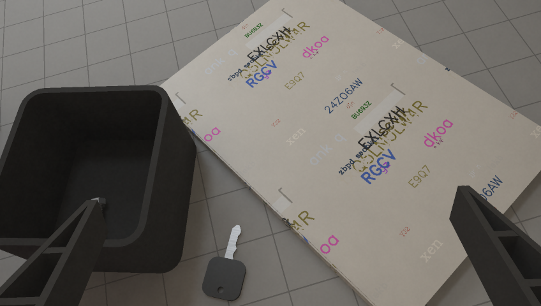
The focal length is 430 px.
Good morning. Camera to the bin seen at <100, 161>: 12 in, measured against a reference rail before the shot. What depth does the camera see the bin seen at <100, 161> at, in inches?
12
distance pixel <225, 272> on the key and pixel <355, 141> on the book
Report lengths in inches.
4.6
